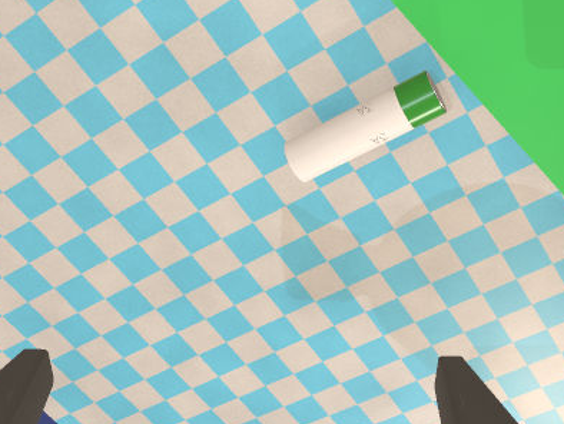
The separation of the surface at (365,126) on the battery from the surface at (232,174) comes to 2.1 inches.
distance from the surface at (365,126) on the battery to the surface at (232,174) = 2.1 inches
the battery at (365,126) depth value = 8.4 inches
